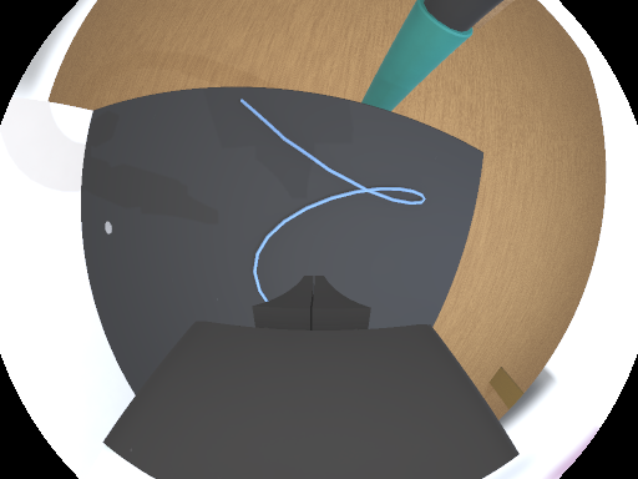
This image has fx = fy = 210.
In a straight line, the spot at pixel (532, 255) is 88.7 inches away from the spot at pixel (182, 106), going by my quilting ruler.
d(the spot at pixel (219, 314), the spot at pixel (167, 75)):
63.5 inches
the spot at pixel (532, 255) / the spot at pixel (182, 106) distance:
88.7 inches
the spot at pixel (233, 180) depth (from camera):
7.9 inches
